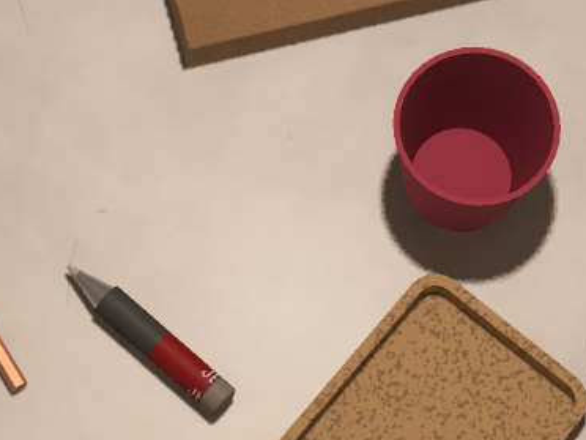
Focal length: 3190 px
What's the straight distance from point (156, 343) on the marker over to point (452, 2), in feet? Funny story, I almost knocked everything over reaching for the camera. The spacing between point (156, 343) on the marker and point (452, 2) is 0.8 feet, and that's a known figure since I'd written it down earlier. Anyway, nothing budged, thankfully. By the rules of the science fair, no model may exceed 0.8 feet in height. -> 0.8 feet.
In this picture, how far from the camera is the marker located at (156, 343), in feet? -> 5.2 feet.
